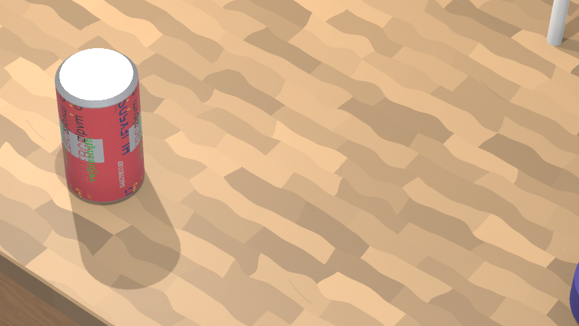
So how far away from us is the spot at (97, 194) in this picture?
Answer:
~141cm.
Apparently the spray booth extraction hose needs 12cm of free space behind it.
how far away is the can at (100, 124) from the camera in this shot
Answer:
~135cm.
